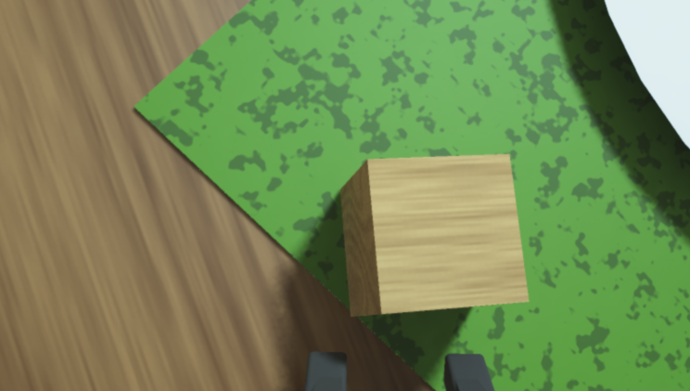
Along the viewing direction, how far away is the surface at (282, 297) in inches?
6.7in.
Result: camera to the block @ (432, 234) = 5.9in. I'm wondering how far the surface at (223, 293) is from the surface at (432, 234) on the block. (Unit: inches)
2.3in.
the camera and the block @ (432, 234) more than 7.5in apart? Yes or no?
No.
